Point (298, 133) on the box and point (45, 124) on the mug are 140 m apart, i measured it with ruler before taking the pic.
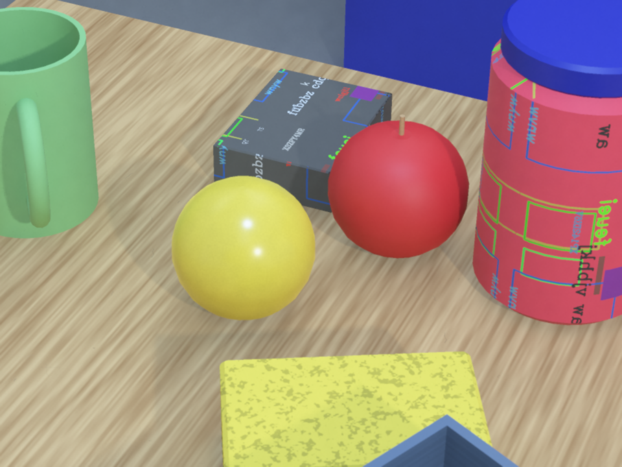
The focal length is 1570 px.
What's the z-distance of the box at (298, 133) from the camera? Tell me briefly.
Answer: 823 mm from the camera.
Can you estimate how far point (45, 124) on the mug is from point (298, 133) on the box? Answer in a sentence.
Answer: 140 m can't be right. It looks like about 141 mm.
